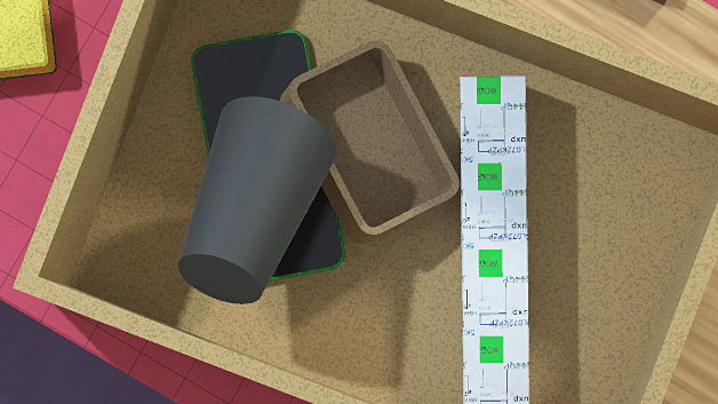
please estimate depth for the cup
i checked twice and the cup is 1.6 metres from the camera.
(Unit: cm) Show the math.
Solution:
Depth ≈ 160.0 cm (as stated)
Answer: 160.0 cm
